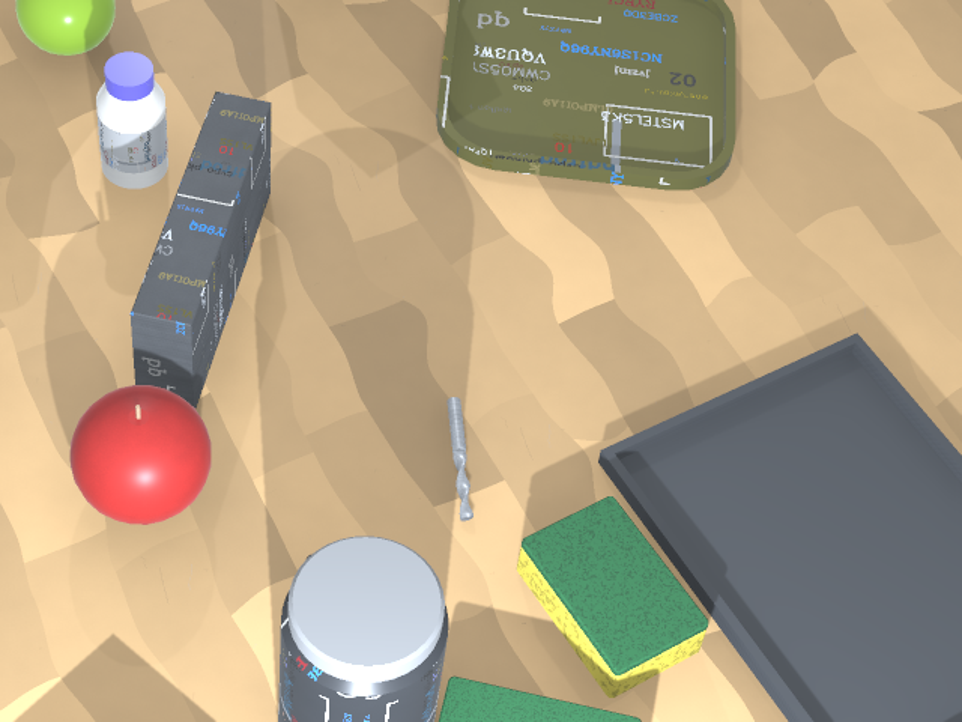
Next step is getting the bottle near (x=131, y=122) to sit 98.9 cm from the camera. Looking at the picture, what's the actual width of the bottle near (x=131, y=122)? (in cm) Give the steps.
Distance from the camera: about 130.2 cm
Endpoints: (98, 122), (166, 119)
Size in pixels = sqrt((166 - 98)^2 + (122 - 119)^2) = 68 px
Focal length: about 2080 px
True size = distance from the camera * size in pixels / focal length = 130.2 * 68 / 2080 = 4.3 cm
